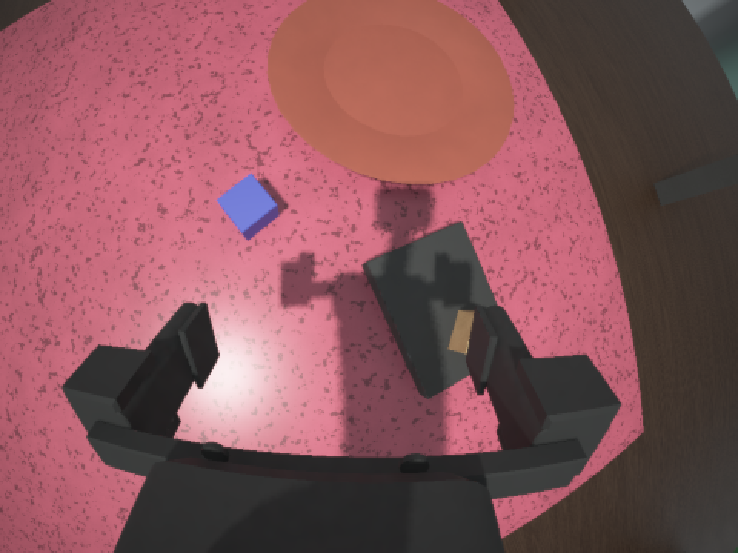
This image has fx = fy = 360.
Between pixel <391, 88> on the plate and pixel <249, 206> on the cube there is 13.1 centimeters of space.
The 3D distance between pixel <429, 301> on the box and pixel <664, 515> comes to 192.4 centimeters.
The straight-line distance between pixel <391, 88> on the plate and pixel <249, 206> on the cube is 13.1 centimeters.
